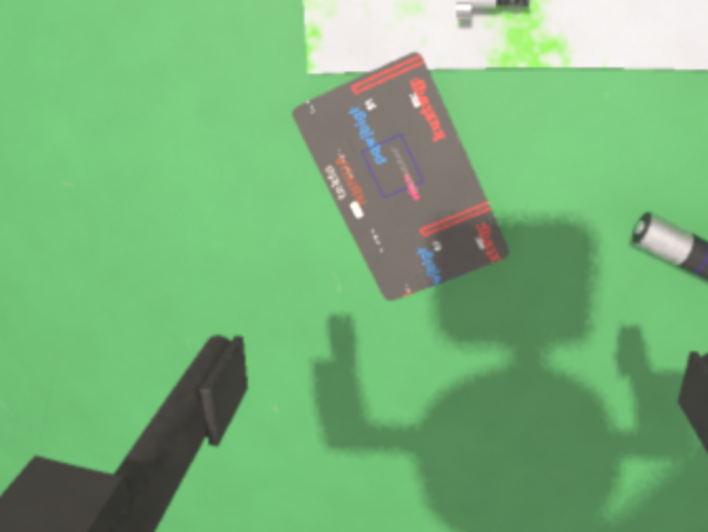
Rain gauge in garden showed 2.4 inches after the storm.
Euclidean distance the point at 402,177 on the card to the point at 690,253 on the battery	4.4 inches
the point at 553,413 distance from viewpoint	10.3 inches
